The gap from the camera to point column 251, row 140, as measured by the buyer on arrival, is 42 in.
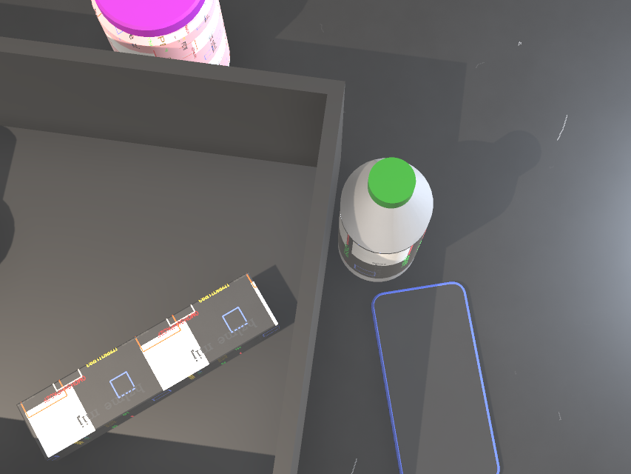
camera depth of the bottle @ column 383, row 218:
35.8 in
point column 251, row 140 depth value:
42 in
